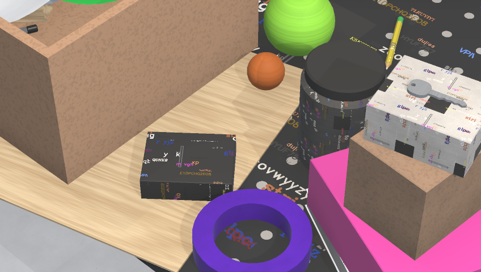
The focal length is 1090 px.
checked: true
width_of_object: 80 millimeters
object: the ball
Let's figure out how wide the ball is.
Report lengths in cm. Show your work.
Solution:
Physical size = 8.0 cm (as stated)
So the width is 8.0 cm.
